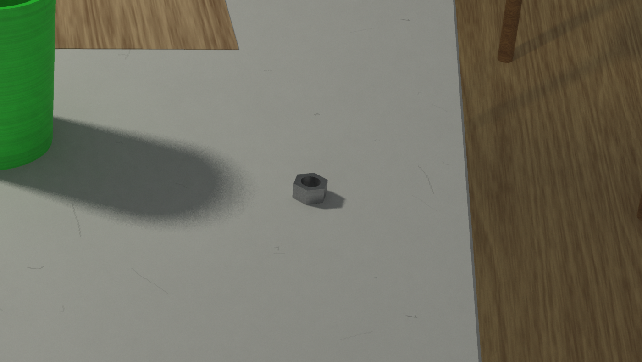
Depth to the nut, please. 1.193 m
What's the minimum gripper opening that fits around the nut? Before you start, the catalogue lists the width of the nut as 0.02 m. 0.02 m
